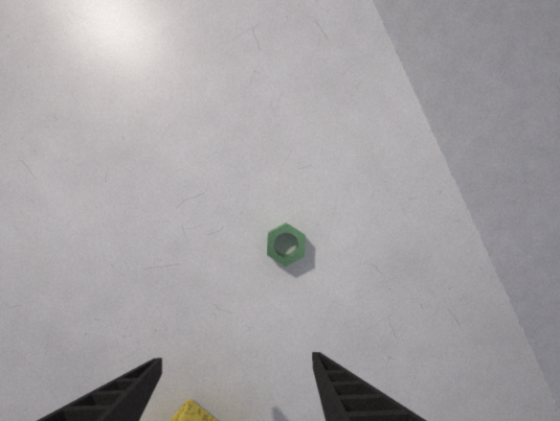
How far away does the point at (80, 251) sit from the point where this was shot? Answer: Around 216 mm.
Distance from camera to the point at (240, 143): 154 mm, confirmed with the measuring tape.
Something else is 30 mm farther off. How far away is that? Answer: 184 mm.
